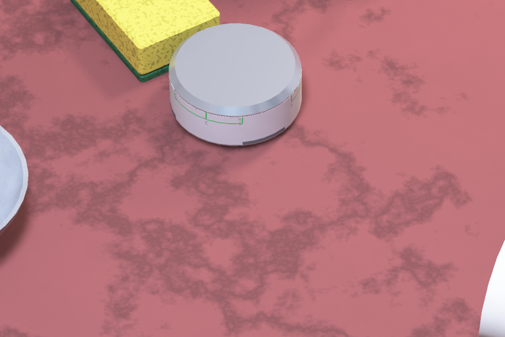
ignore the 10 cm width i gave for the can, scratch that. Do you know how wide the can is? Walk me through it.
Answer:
Distance ≈ 180.5 cm
Edges: (169, 84), (301, 84)
Size in pixels = 301 - 169 = 132 px
Focal length ≈ 2840 px
Actual size = distance · size in pixels / focal length = 180.5 · 132 / 2840 = 8.4 cm
